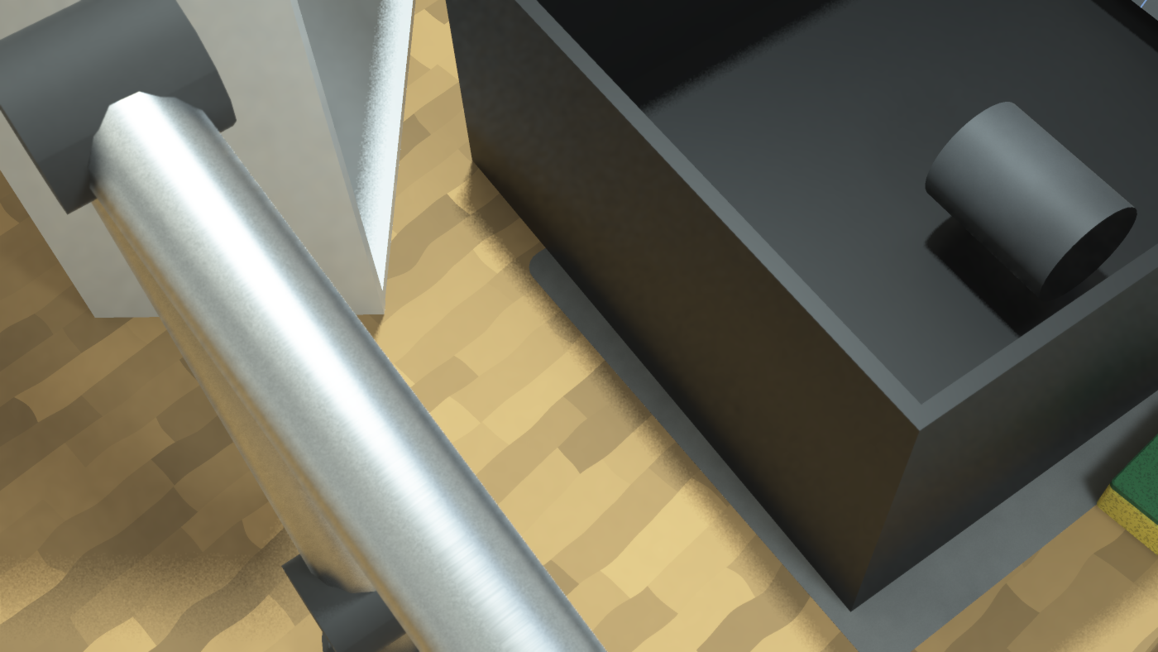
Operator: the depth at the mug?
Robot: Approximately 31.1 inches.
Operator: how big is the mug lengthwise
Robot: Around 4.7 inches, longest side.
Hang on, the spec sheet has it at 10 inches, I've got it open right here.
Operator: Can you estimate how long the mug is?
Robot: No need to estimate: it's 10 inches.
